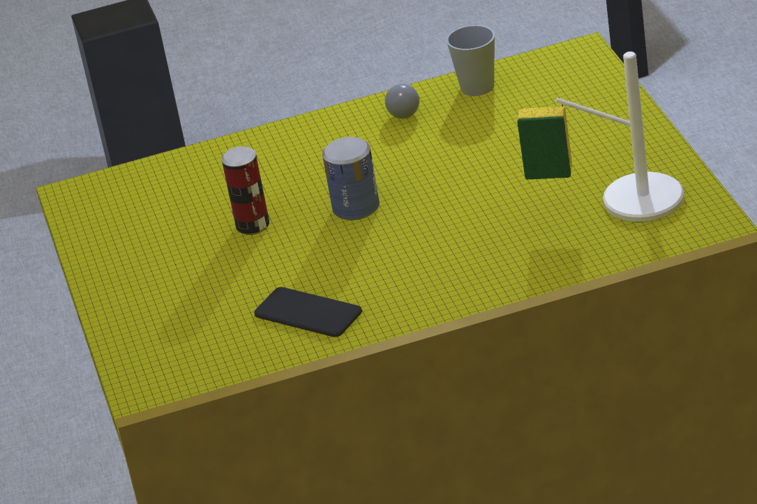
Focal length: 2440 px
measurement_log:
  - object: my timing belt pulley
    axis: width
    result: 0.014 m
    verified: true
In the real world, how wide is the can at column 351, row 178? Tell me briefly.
Something like 0.07 m.

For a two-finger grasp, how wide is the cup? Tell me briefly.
Looks like 0.07 m.

